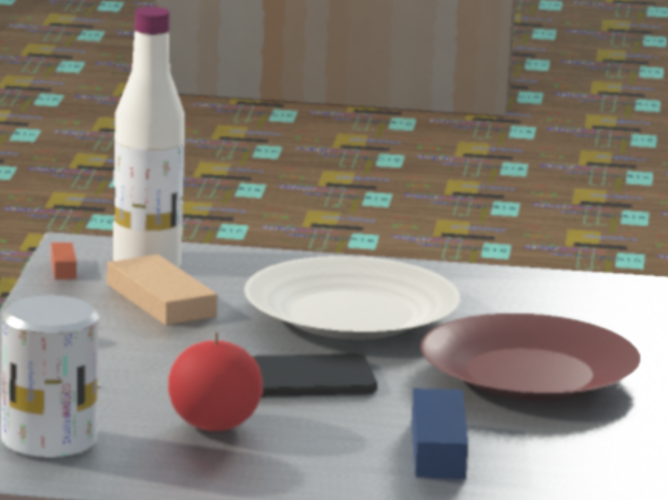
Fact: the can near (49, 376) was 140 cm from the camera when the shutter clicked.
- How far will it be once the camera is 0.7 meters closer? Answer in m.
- 0.7 meters
